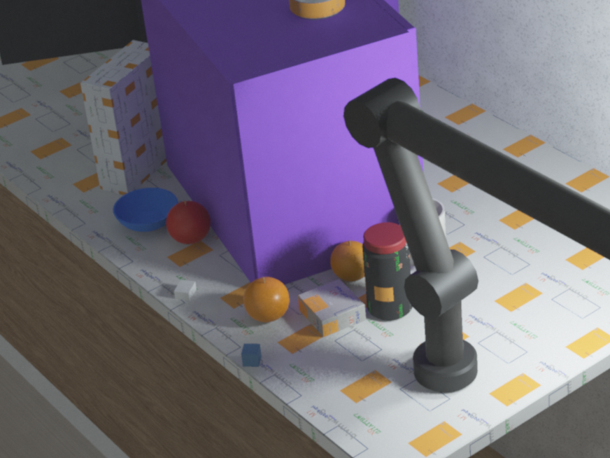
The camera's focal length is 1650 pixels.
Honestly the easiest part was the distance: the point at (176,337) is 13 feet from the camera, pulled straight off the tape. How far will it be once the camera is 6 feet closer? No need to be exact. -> Going by the figure you gave, it's 7 feet.
